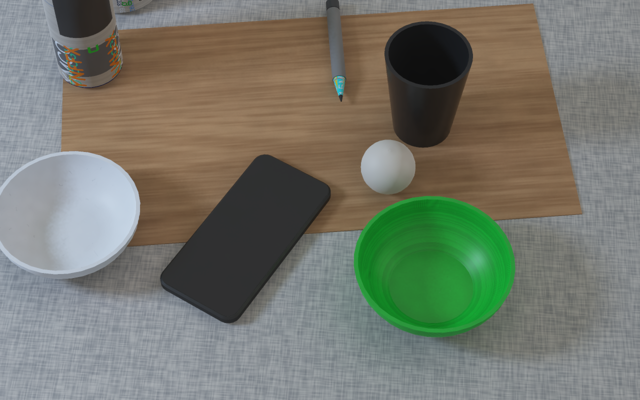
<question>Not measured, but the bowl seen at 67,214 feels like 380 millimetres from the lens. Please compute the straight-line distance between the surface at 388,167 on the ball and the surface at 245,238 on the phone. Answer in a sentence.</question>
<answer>The direct distance between the surface at 388,167 on the ball and the surface at 245,238 on the phone works out to 119 millimetres.</answer>
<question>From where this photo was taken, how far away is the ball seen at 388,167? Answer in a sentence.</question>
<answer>The z-distance from the camera to the ball seen at 388,167 is 1040 millimetres.</answer>
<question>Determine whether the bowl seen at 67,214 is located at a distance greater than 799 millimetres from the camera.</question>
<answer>Yes</answer>
